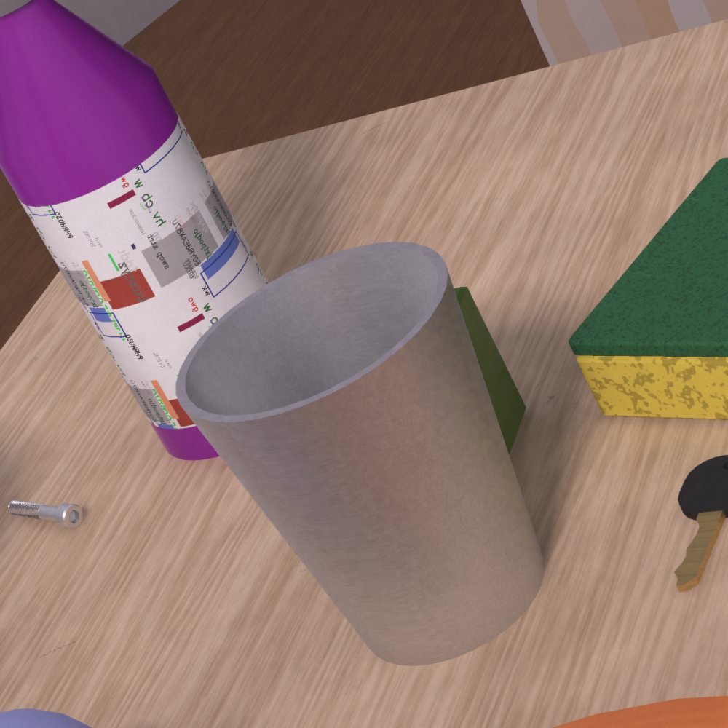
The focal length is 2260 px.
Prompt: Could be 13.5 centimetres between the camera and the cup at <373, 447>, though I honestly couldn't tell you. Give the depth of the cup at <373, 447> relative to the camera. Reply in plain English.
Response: The distance between the lens and the cup at <373, 447> is 61.7 centimetres.

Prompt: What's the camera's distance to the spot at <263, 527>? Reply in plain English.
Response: In camera coordinates, the spot at <263, 527> has a depth of 77.4 centimetres.

